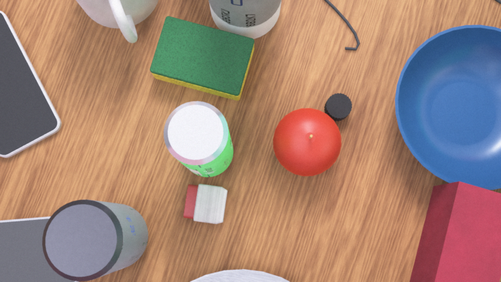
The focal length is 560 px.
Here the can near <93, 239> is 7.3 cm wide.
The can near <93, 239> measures 7.3 cm across.
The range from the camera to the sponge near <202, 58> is 64.8 cm.
